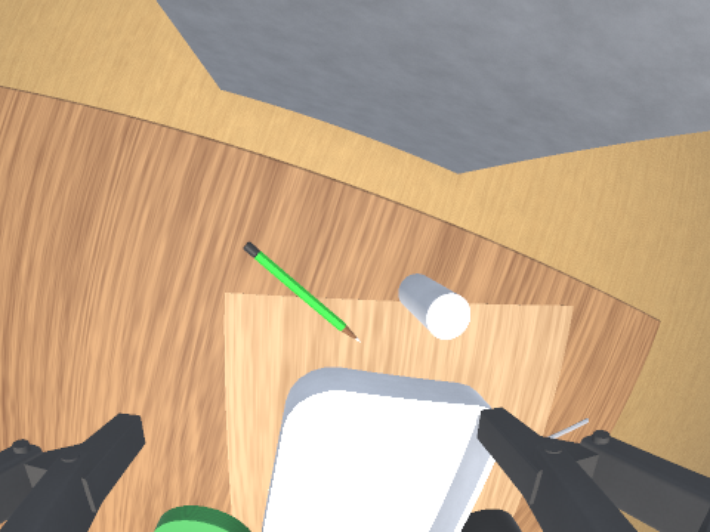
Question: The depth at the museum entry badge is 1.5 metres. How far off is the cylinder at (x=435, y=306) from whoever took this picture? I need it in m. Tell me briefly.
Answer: Close to 0.244 metres.

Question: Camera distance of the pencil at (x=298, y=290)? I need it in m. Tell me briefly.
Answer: I'd estimate 0.302 metres.

